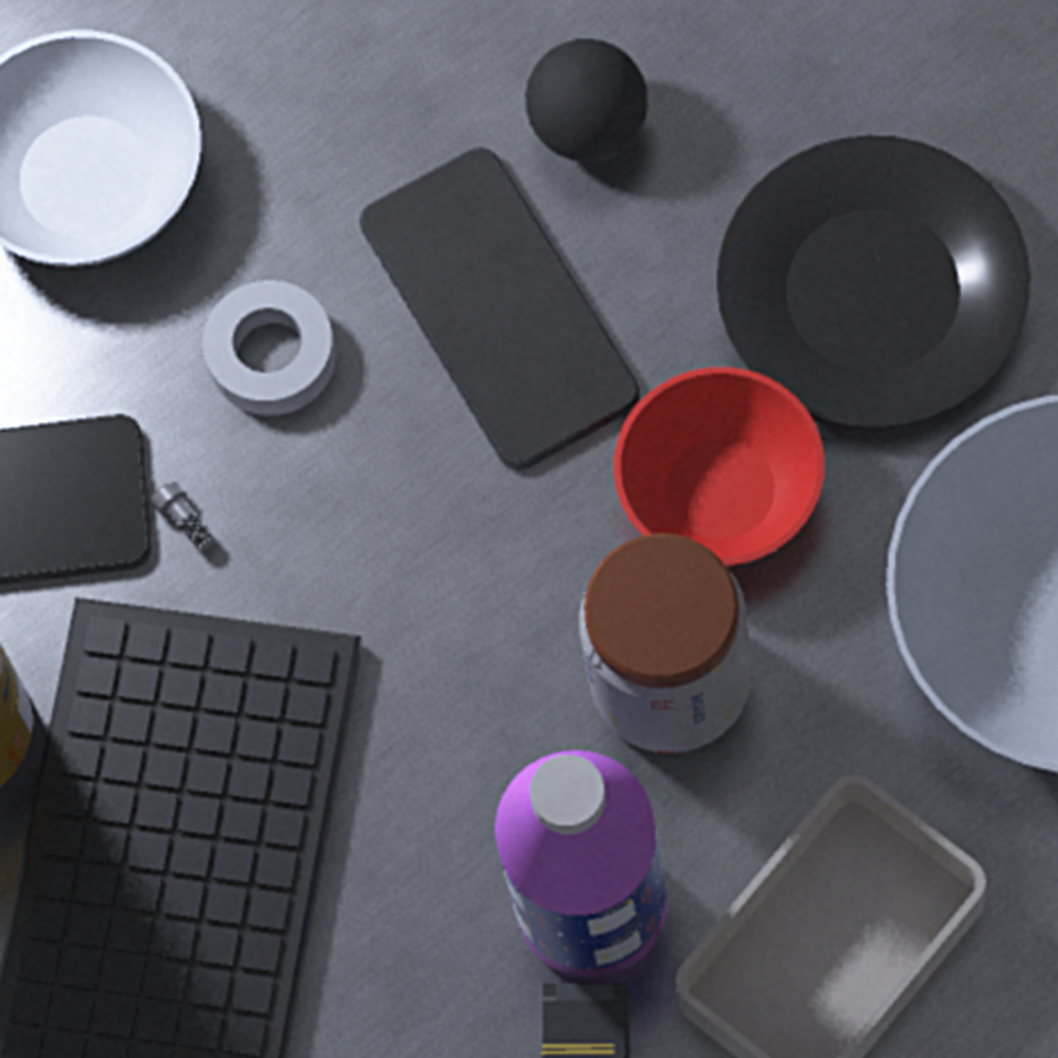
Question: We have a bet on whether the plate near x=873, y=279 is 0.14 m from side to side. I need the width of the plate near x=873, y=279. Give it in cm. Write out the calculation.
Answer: Depth ≈ 220.4 cm
Opposite edges: (751, 191), (997, 364)
Size in the image = sqrt((997 - 751)^2 + (364 - 191)^2) = 301 px
Focal length ≈ 4820 px
Physical size = depth * size in the image / focal length = 220.4 * 301 / 4820 = 13.8 cm
